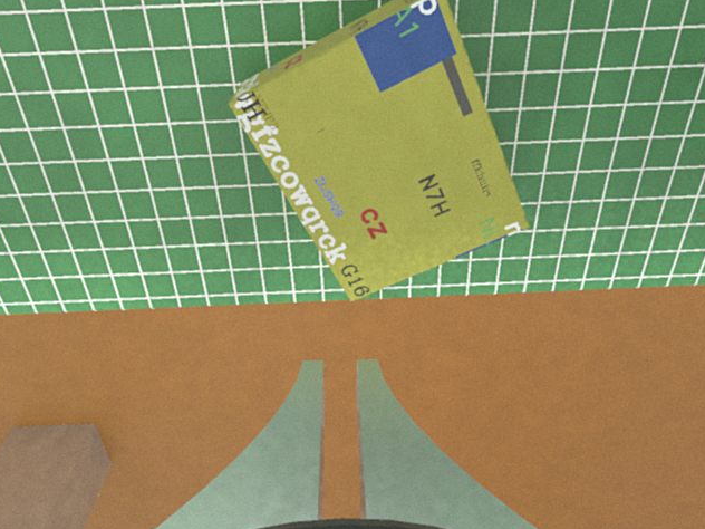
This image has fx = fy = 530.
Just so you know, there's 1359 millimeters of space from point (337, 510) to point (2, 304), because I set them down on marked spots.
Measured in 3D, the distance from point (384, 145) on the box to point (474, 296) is 929 millimeters.
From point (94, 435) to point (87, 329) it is 297 millimeters.
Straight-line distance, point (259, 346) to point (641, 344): 813 millimeters.
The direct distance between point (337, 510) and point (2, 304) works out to 1359 millimeters.
